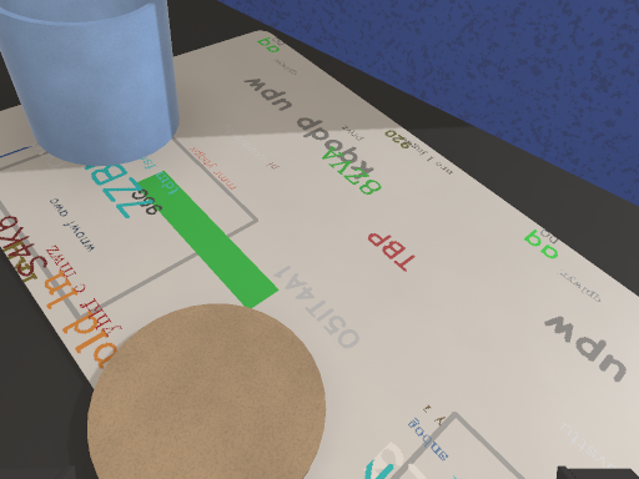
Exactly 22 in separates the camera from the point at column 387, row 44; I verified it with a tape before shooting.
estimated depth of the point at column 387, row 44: 22 in
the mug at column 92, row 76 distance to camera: 8 in
